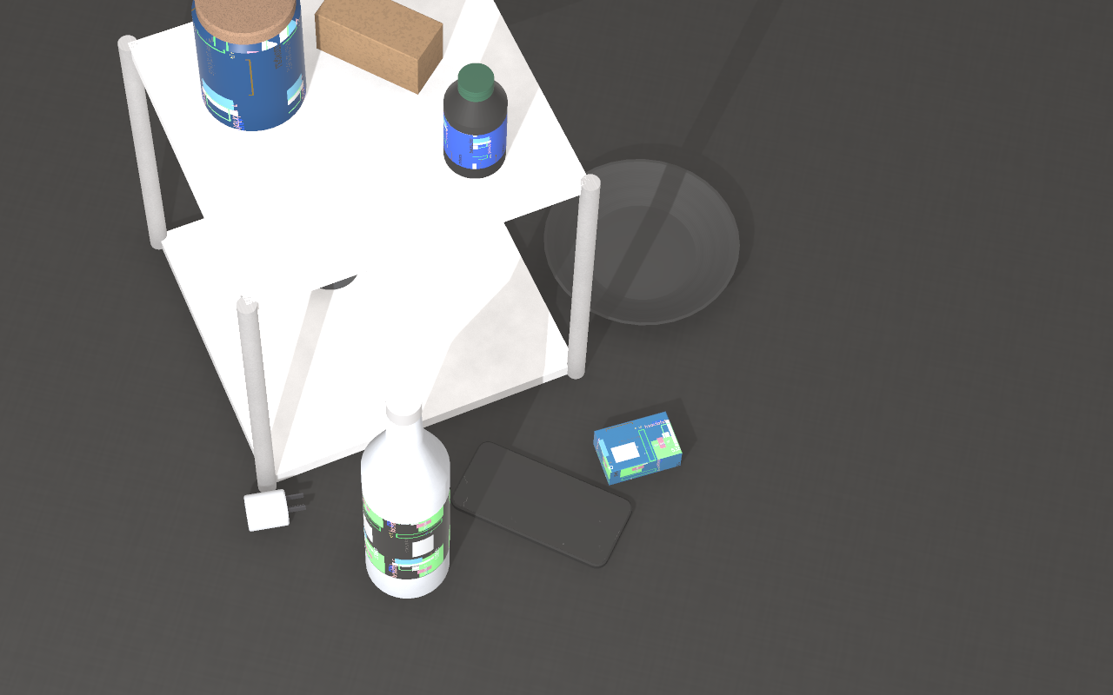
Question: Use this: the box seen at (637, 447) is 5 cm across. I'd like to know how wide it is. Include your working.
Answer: Actual size ≈ 5.0 cm (from the question)
So the width is 5.0 cm.
